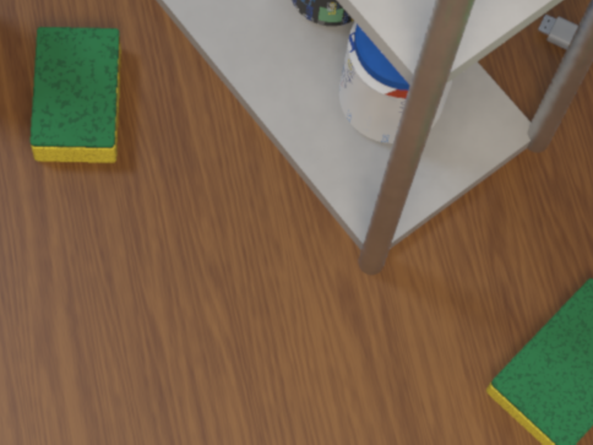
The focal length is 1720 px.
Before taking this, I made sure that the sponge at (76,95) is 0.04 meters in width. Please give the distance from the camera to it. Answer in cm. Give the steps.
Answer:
Actual span = 4.0 cm (given)
Edges: (33, 93), (118, 96)
Apparent span = sqrt((118 - 33)^2 + (96 - 93)^2) = 85 px
Depth = focal length * actual span / apparent span = 1720 * 4.0 / 85 = 80.9 cm
